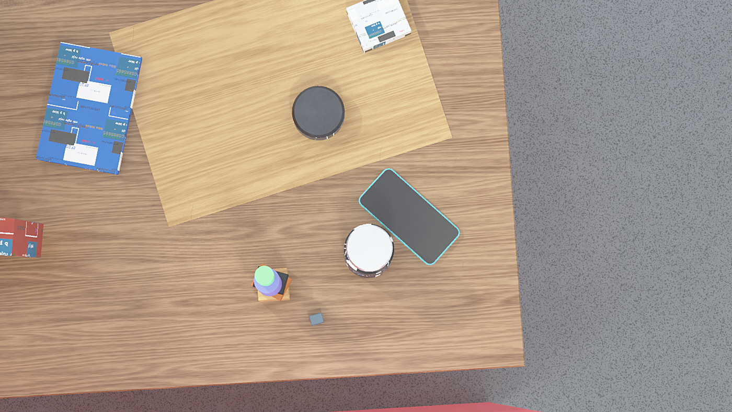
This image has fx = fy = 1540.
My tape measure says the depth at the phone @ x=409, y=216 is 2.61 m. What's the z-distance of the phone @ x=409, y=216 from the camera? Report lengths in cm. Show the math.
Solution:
Depth ≈ 261.0 cm (given)
Answer: 261.0 cm
